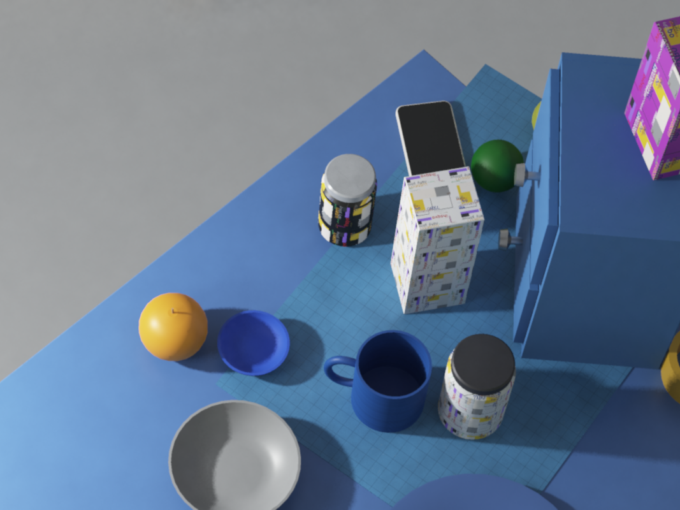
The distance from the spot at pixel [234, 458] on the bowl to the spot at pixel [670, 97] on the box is 0.67 meters.
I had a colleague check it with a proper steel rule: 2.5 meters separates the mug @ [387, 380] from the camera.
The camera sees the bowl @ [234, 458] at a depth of 2.44 meters.
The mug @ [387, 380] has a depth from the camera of 2.5 meters.
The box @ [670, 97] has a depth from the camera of 2.17 meters.
